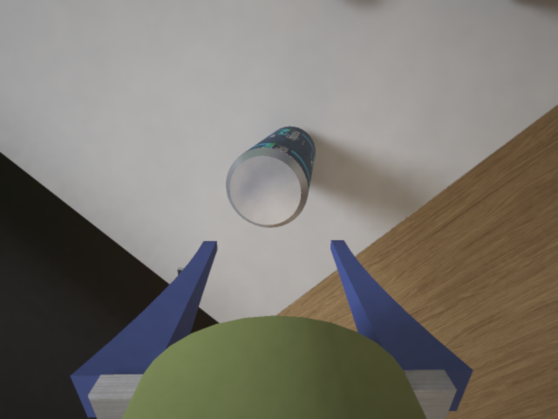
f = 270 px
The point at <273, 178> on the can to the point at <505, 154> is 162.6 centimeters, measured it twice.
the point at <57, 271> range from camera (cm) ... 53.3
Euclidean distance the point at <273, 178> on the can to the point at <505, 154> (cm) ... 162.6
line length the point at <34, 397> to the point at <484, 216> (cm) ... 186.4
